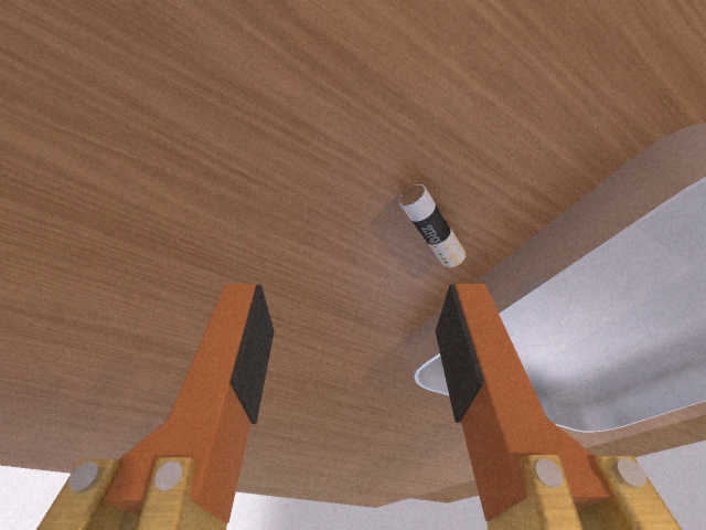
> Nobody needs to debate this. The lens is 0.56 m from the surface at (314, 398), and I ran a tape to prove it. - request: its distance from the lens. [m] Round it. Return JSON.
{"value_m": 0.56}
